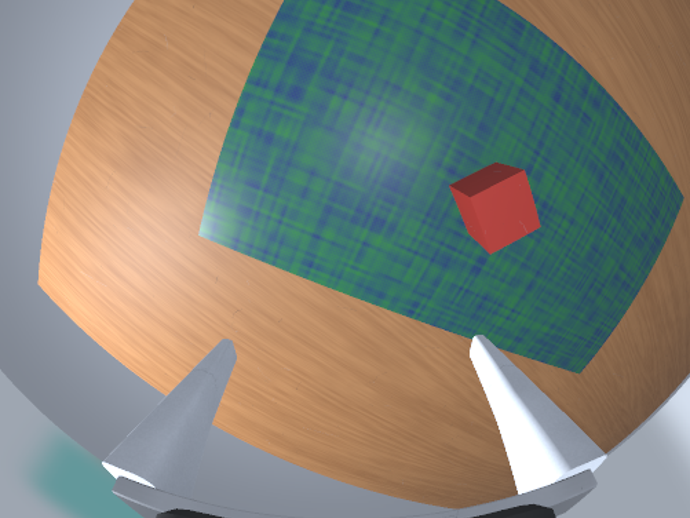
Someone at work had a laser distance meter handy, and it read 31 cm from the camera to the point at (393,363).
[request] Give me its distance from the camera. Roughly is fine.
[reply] 31 cm
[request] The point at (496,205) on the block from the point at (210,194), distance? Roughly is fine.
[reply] 23 cm
